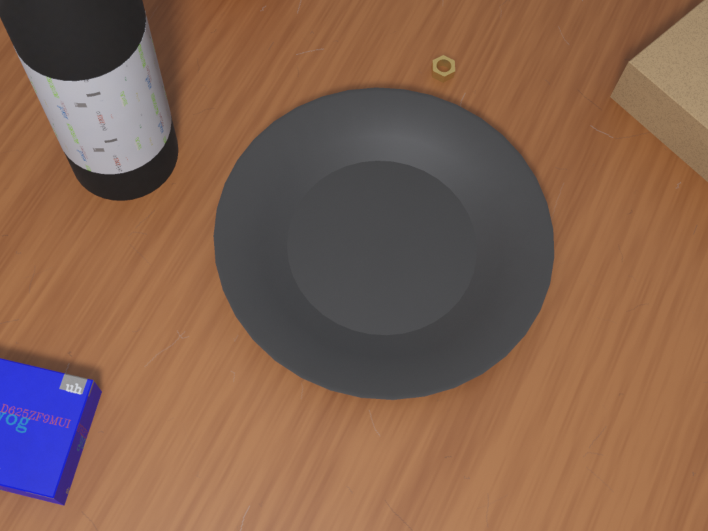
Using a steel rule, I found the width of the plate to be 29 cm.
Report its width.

29 cm

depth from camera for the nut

93.9 cm

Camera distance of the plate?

86.1 cm

